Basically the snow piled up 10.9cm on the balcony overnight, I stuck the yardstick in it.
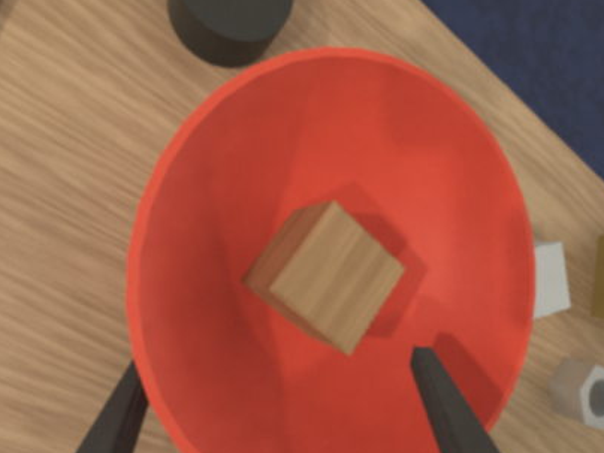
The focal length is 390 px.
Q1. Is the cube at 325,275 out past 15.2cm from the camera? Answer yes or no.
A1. No

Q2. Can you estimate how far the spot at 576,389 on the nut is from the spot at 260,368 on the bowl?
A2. Roughly 17.8cm

